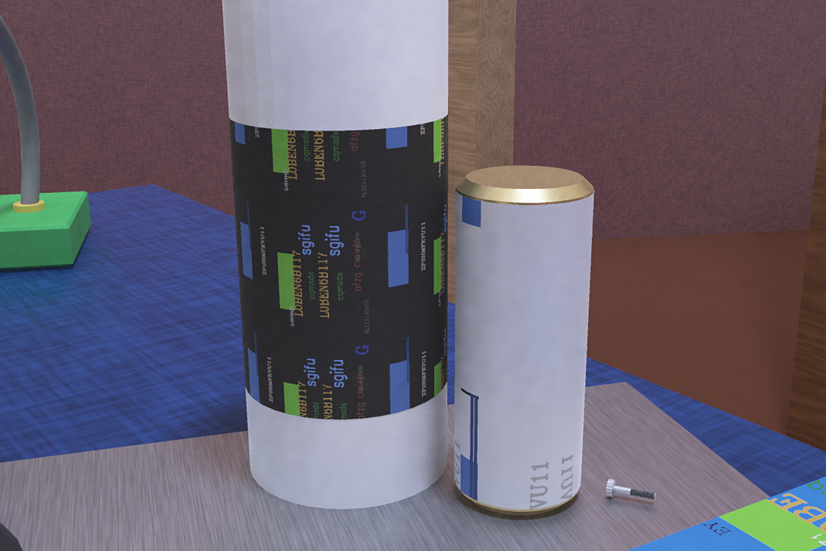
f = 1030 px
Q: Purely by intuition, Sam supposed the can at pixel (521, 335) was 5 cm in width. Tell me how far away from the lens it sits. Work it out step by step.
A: Physical size ≈ 5.1 cm
Opposite edges: (455, 340), (587, 341)
Apparent size = √((587 − 455)² + (341 − 340)²) = 132 px
Depth = focal length × physical size / apparent size = 1030 × 5.1 / 132 = 39.8 cm
